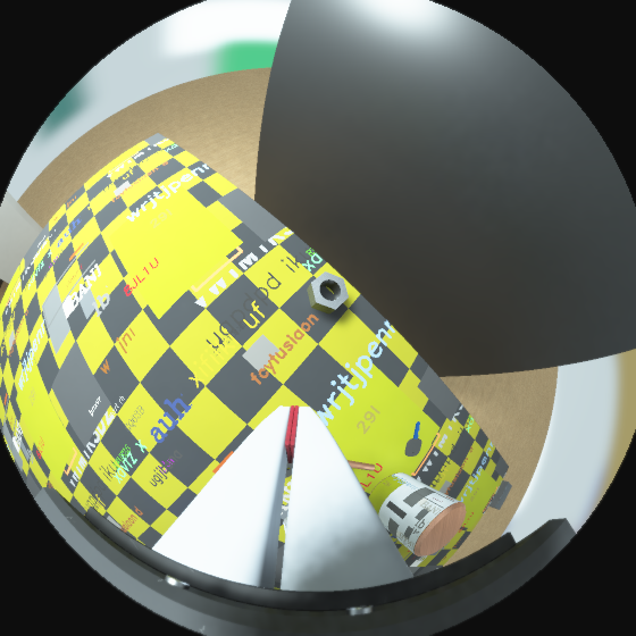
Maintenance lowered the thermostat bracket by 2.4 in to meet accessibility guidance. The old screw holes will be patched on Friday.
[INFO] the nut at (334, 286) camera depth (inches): 9
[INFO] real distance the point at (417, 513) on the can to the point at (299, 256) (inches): 13
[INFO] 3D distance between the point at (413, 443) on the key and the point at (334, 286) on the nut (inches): 9
